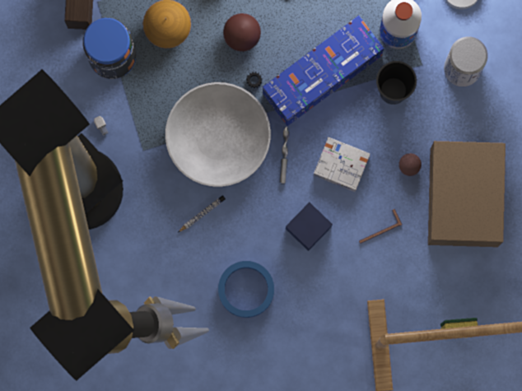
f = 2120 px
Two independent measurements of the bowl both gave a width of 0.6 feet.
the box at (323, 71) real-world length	0.7 feet
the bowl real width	0.6 feet
